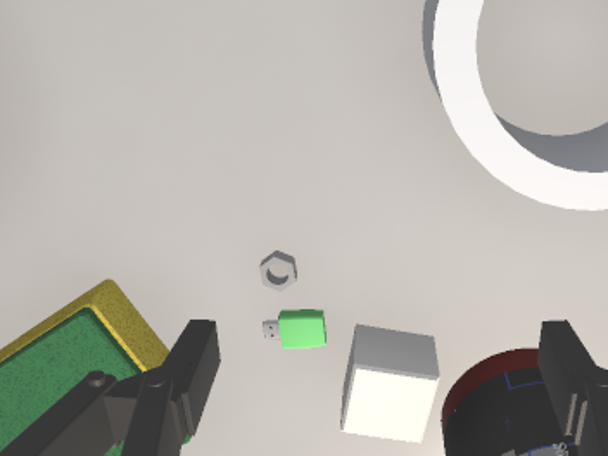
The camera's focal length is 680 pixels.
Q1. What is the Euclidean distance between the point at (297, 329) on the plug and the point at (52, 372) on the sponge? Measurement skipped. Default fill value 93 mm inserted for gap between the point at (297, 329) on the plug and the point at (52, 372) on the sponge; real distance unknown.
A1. About 100 mm

